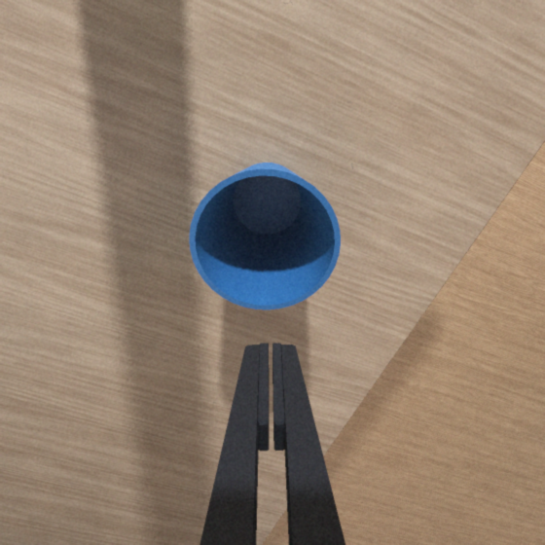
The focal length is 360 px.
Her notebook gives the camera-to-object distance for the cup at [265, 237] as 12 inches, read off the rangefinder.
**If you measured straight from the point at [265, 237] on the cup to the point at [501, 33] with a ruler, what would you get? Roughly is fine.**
9 inches

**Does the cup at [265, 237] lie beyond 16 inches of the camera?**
No

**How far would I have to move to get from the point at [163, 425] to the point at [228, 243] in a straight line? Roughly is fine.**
11 inches

